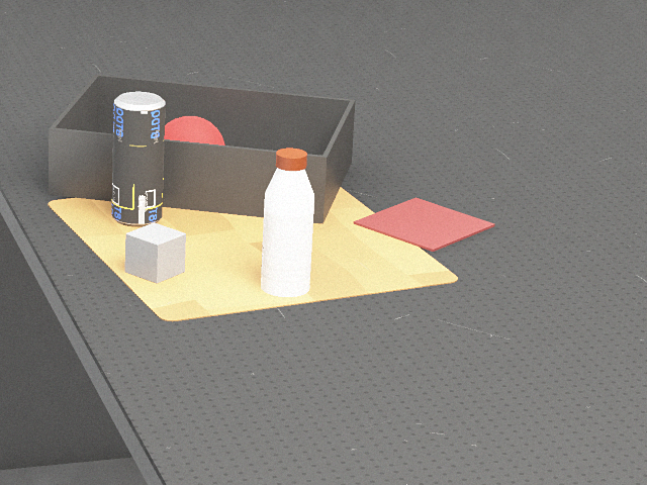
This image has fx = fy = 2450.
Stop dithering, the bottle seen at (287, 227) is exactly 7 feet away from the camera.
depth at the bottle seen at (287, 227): 7 feet.
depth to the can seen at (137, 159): 7.4 feet.
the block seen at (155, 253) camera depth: 7.1 feet.
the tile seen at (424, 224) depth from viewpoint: 7.7 feet.
